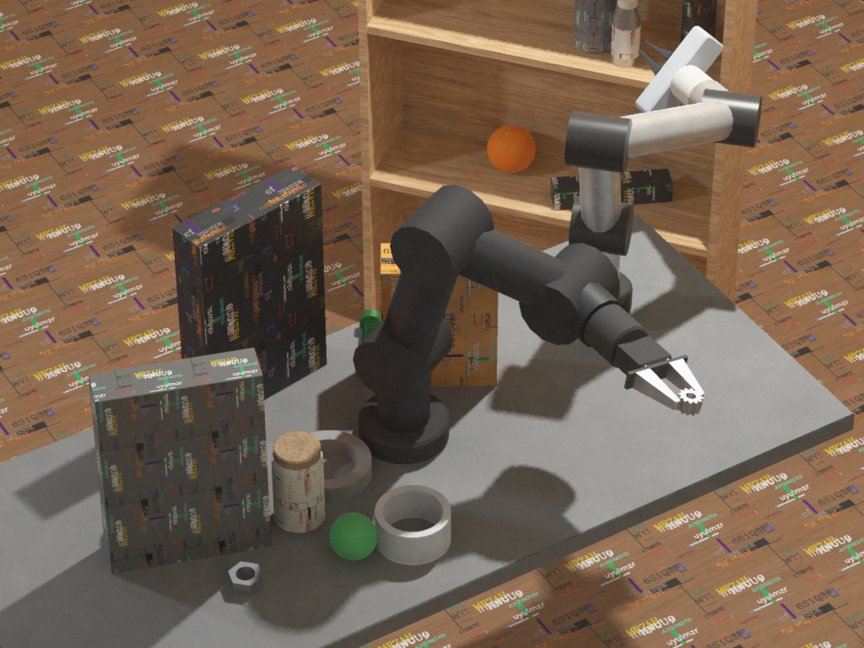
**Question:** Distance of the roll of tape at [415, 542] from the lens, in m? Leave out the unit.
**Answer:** 3.81

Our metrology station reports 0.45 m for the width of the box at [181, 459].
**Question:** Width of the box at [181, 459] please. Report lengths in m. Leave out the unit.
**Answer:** 0.45

